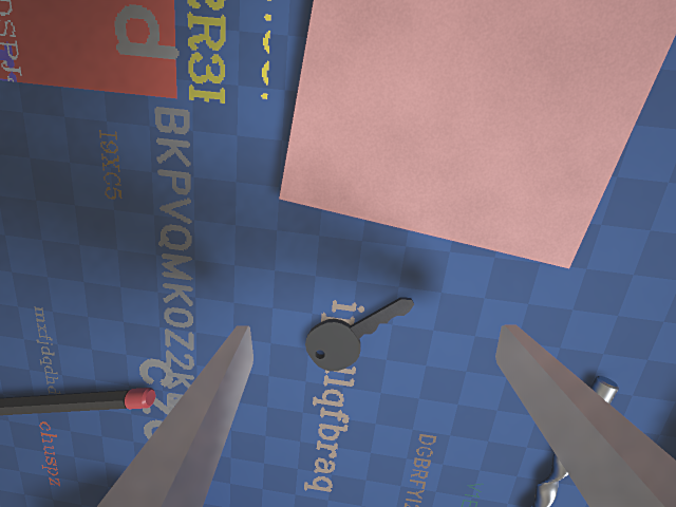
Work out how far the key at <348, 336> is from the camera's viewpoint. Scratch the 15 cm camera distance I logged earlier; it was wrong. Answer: 12.6 cm
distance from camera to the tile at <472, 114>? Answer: 9.8 cm
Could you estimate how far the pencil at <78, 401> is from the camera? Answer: 14.2 cm
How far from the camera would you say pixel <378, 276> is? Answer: 12.2 cm
